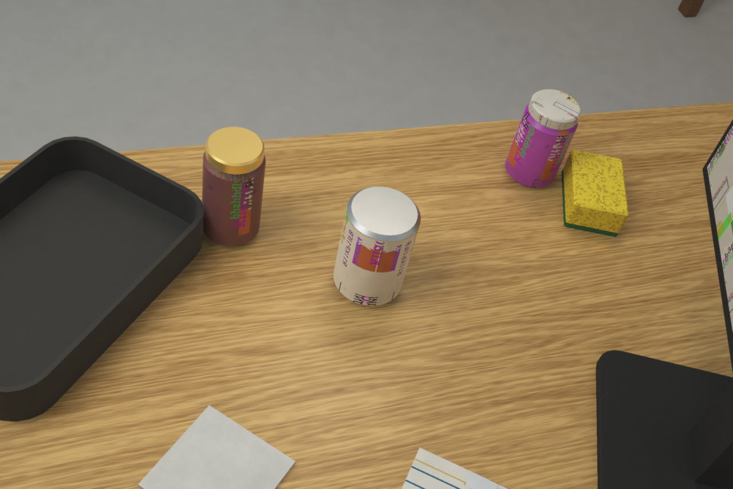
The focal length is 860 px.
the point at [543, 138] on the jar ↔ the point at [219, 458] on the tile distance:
52cm
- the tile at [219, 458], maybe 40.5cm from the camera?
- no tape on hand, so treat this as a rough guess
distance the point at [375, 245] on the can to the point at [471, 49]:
167.9cm
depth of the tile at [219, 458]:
75.2cm
